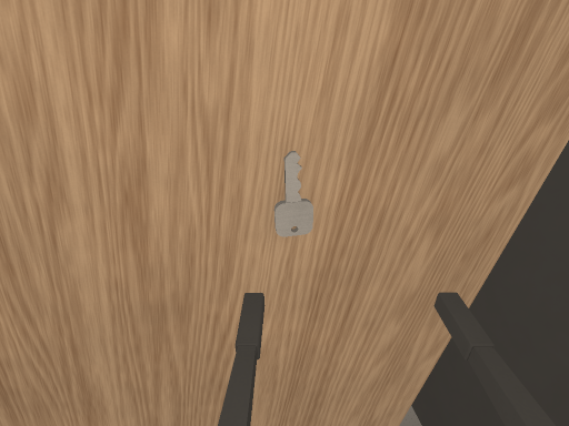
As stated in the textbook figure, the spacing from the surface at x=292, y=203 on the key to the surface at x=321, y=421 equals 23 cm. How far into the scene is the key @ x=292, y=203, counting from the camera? 15.6 cm
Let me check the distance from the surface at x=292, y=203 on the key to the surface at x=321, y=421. 23 cm
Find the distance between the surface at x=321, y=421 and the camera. 27.1 cm
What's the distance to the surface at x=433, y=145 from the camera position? 15.8 cm
